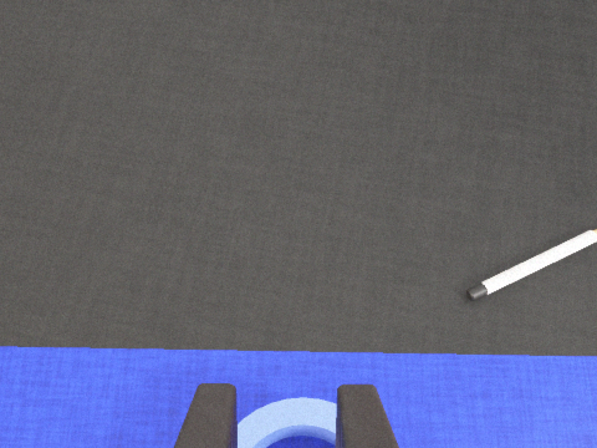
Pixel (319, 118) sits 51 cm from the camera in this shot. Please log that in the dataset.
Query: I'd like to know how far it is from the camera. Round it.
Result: 51 cm
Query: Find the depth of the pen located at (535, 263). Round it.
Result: 45 cm
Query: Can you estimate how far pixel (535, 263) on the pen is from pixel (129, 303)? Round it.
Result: 28 cm
